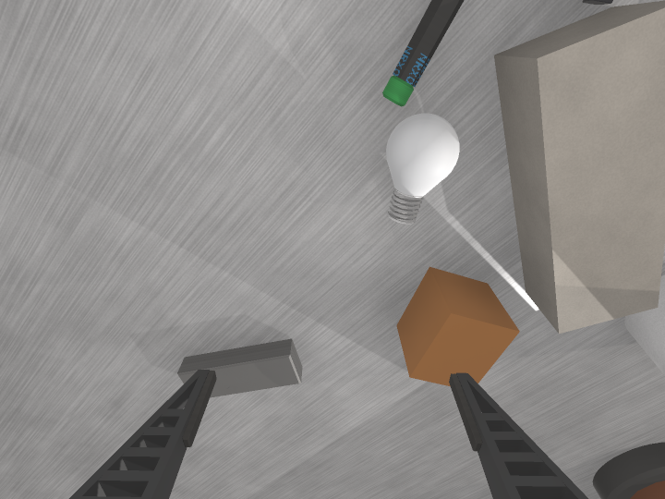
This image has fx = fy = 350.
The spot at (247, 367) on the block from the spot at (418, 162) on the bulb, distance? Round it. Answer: 16 cm.
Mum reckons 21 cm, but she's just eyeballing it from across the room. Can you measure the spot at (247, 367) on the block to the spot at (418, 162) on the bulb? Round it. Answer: 16 cm.
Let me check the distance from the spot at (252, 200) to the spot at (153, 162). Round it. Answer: 5 cm.
